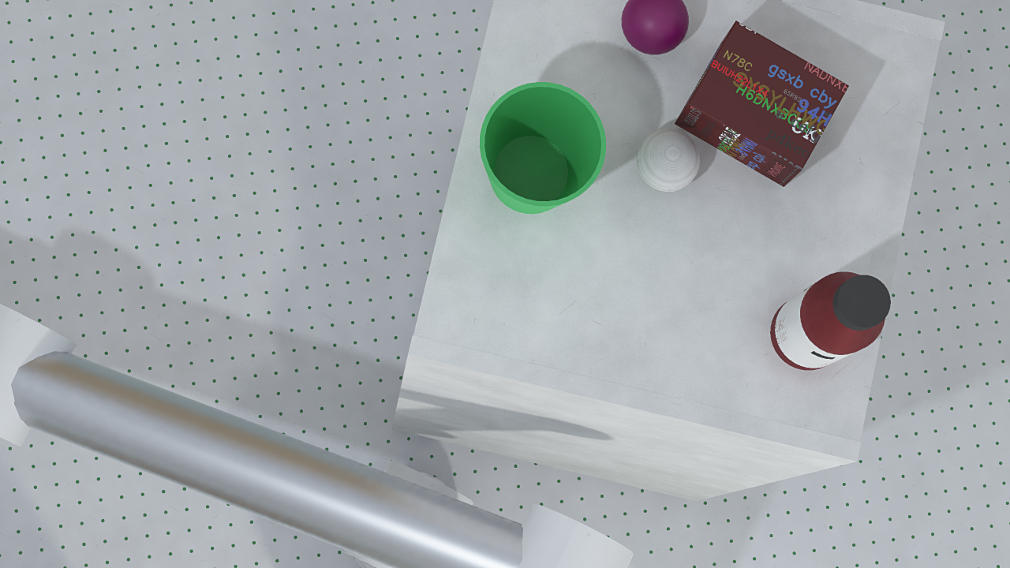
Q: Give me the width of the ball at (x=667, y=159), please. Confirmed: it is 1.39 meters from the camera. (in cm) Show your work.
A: Depth ≈ 139.0 cm, as given
Endpoints: (637, 160), (699, 160)
Size in the image = 699 - 637 = 62 px
Focal length ≈ 1970 px
True size = depth × size in the image / focal length = 139.0 × 62 / 1970 = 4.4 cm
